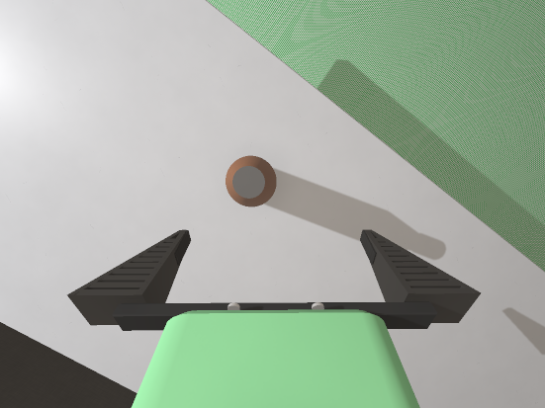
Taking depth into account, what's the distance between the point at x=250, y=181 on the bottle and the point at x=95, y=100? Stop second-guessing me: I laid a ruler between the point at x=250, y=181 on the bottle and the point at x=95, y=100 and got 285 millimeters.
It's 285 millimeters.
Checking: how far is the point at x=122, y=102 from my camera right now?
The camera is 334 millimeters from the point at x=122, y=102.
